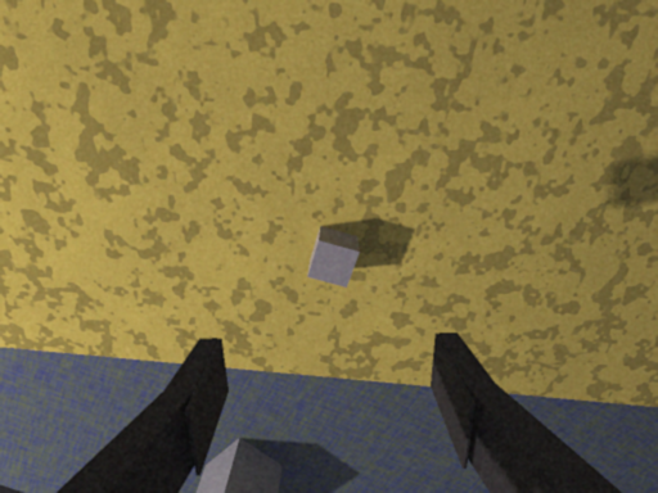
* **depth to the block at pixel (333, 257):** 21.1 cm
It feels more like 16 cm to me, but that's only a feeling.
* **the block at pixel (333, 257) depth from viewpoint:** 21.1 cm
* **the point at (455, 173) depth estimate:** 21.5 cm
